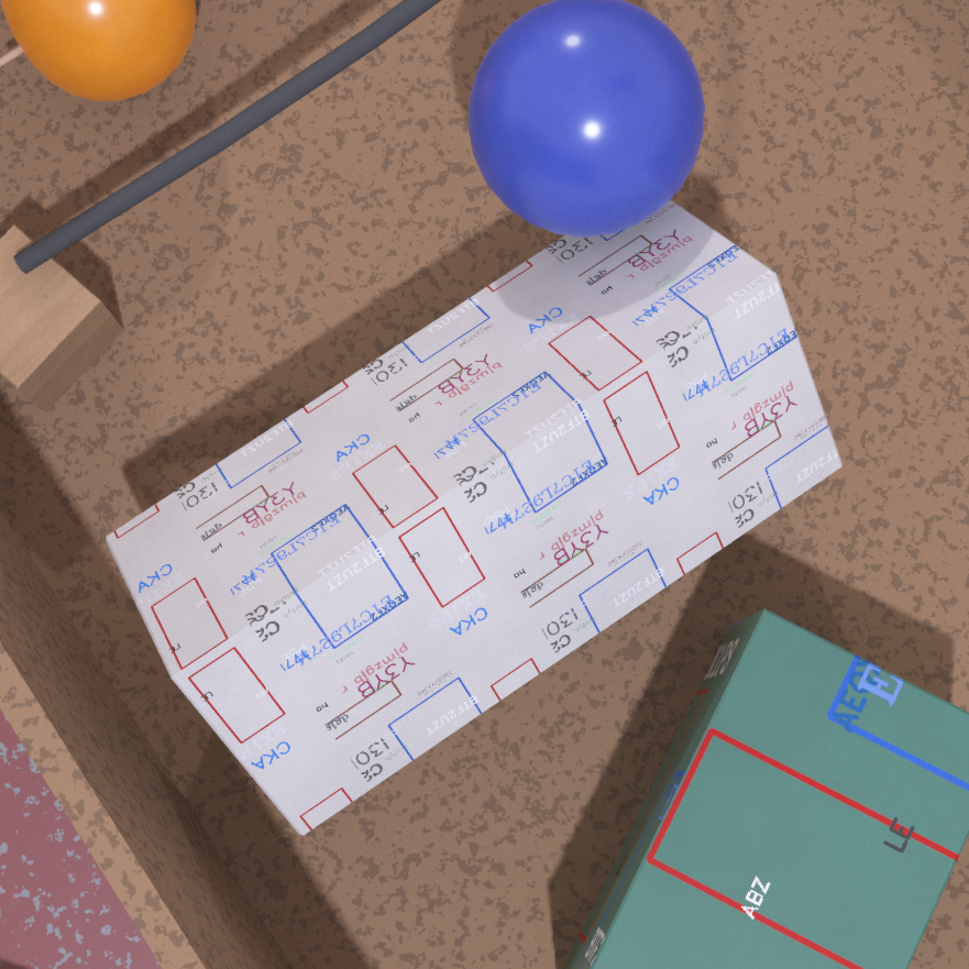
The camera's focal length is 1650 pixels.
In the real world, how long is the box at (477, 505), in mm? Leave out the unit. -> 191
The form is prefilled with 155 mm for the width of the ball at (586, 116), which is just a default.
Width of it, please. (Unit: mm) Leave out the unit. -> 64
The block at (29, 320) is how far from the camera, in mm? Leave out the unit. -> 506
